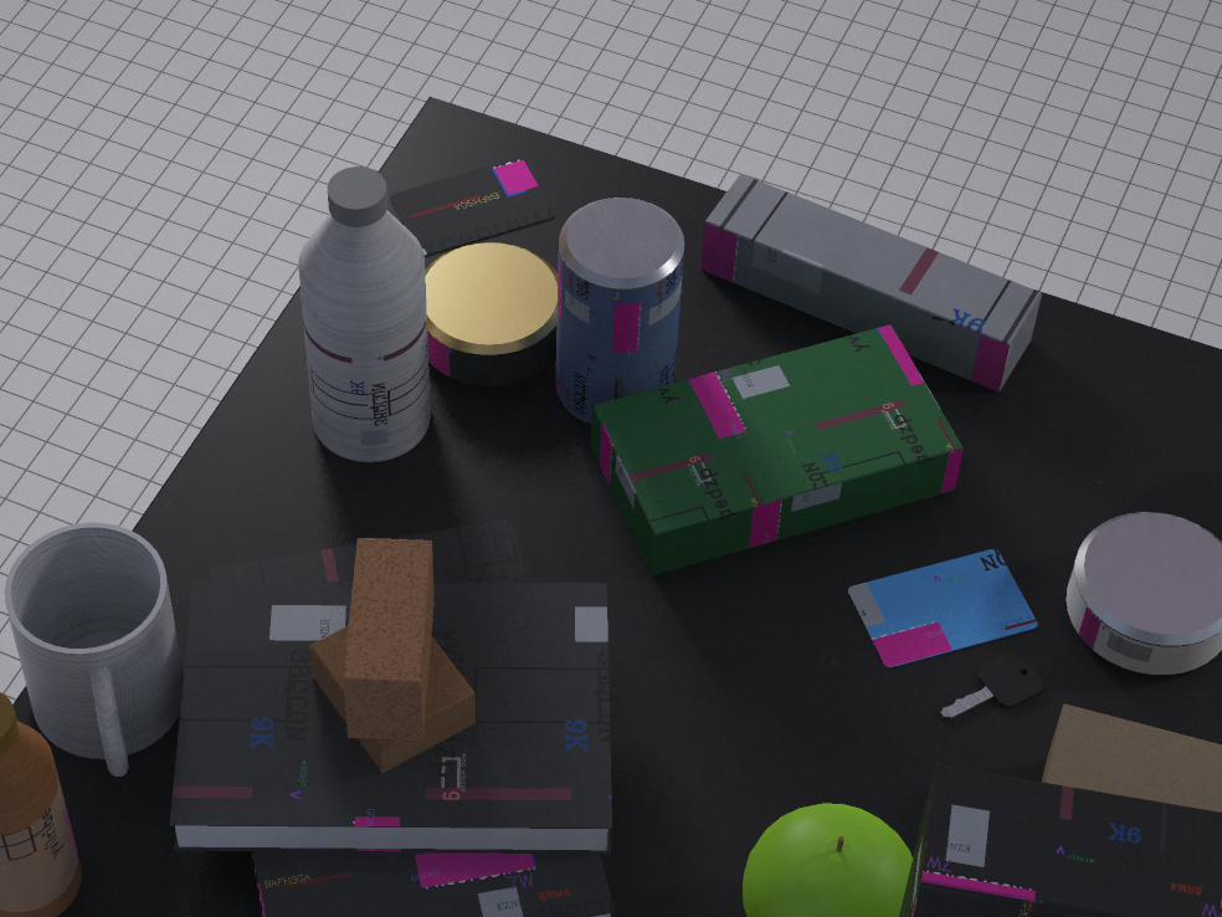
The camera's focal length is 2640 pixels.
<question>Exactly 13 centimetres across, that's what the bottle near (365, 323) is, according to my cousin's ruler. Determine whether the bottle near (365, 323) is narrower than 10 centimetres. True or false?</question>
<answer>false</answer>
